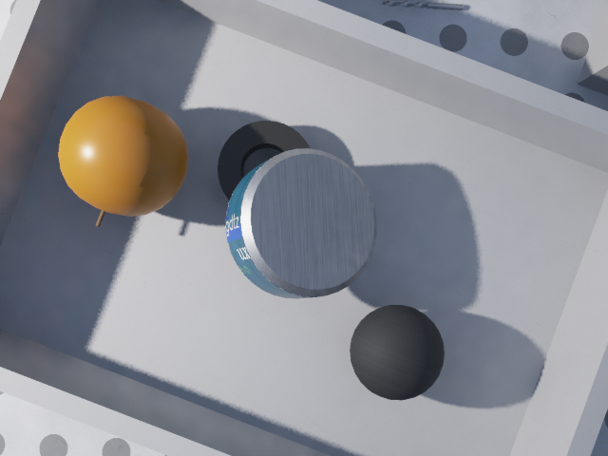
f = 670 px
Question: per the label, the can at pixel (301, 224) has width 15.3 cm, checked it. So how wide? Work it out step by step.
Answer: Real span = 15.3 cm (from the question)
Answer: 15.3 cm
